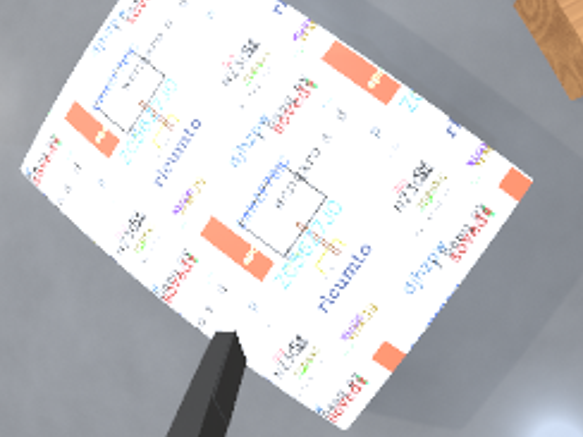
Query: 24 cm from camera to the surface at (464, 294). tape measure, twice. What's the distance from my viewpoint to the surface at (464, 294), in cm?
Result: 24cm
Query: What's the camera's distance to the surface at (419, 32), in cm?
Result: about 23.4cm
